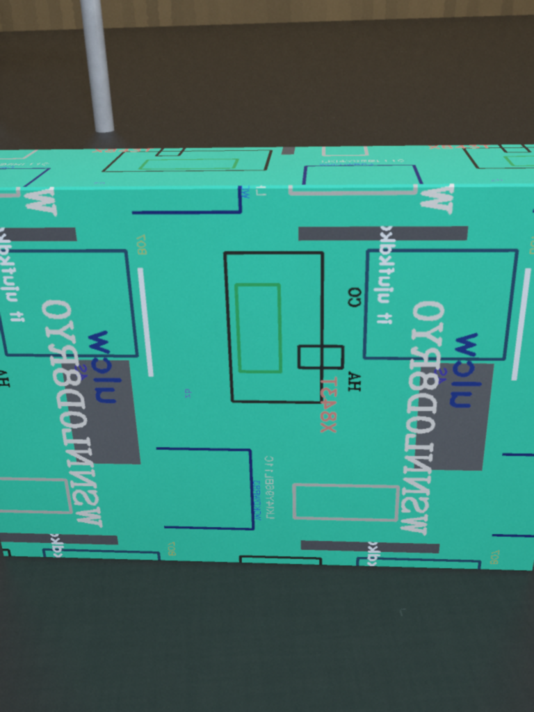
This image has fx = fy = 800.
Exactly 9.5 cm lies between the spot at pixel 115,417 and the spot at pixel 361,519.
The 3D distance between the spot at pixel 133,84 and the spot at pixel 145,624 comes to 141.2 cm.
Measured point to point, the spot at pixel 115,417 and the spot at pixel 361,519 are 9.5 cm apart.
